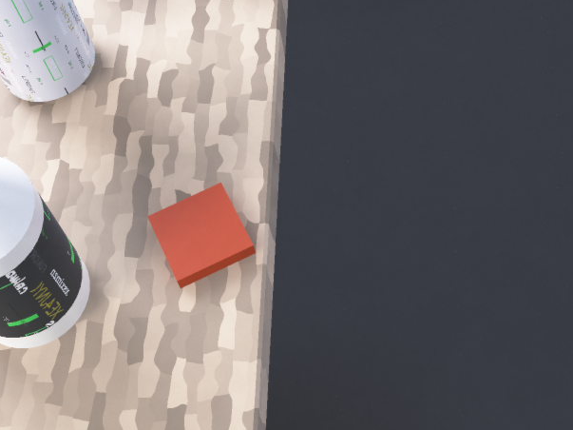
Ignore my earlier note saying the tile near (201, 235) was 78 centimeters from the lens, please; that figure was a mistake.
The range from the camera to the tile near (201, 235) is 60 centimeters.
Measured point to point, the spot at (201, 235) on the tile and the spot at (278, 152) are 9 centimeters apart.
